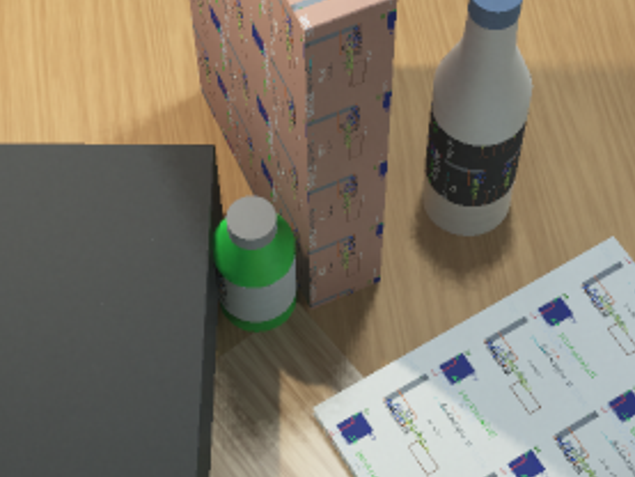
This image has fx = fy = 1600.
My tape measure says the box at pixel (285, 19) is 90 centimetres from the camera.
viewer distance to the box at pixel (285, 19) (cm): 90
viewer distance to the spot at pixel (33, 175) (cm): 111.6
